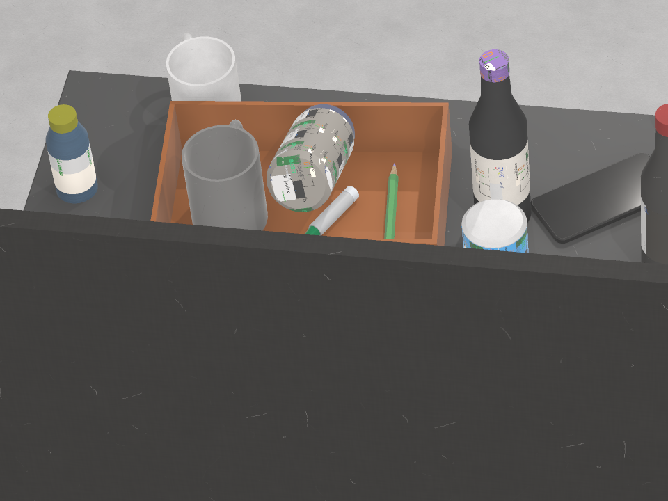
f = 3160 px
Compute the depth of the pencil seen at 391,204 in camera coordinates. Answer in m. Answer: 3.36 meters
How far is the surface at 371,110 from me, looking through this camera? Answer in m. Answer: 3.38 meters
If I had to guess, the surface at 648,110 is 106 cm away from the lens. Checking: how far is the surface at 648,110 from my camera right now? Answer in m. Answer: 4.47 meters
